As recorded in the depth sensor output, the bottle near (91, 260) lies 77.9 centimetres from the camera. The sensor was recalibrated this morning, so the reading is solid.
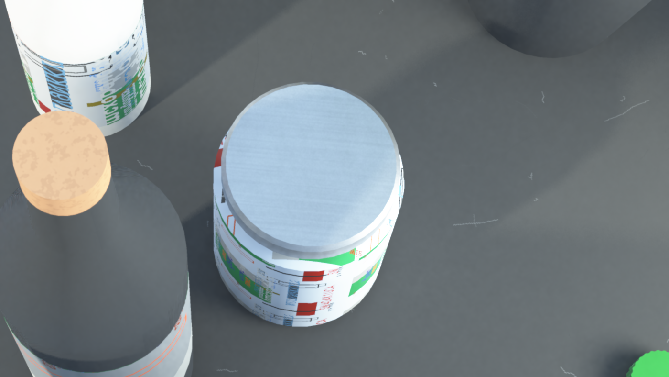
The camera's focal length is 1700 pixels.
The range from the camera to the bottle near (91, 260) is 77.9 centimetres.
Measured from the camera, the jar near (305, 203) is 94.1 centimetres away.
